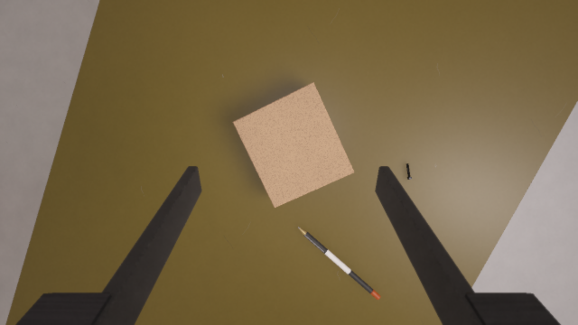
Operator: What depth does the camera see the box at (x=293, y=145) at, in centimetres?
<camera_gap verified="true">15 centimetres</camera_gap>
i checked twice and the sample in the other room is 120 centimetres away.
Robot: 15
